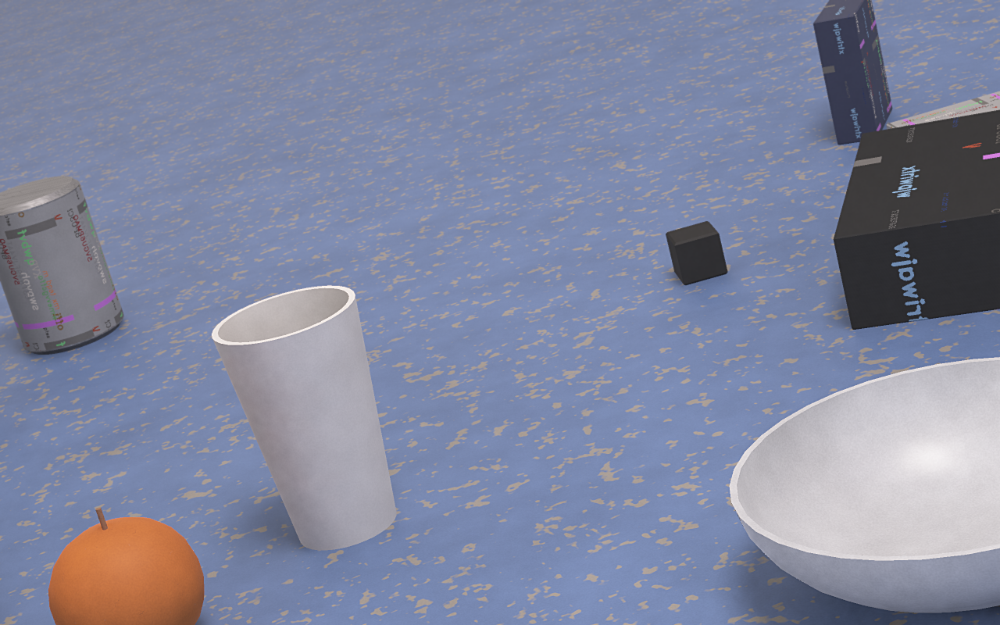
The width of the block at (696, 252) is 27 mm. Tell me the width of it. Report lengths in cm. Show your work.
Real size: about 2.7 cm (given)
Answer: 2.7 cm
